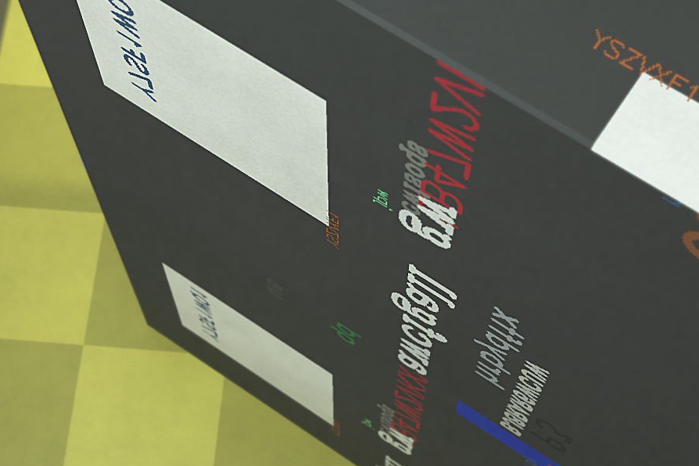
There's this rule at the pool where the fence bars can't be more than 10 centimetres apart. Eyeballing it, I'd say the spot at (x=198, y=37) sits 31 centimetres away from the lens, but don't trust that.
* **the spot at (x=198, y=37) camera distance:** 24.2 centimetres
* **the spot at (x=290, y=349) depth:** 38.1 centimetres
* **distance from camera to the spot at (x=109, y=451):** 45.5 centimetres
